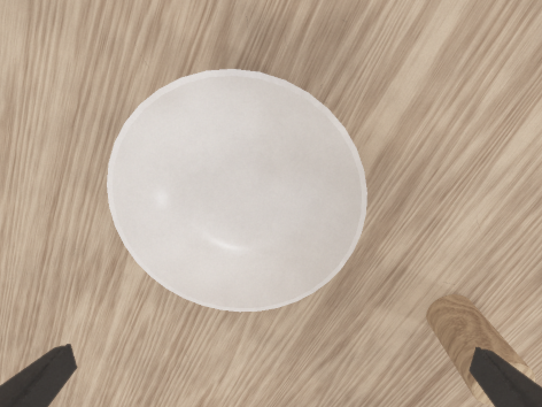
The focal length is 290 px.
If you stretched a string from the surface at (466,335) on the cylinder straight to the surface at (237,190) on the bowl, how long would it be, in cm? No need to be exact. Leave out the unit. 18
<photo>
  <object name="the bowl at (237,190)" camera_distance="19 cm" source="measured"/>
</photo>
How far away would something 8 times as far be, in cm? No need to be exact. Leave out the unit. 152
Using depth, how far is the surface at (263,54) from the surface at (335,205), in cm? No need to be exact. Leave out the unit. 10
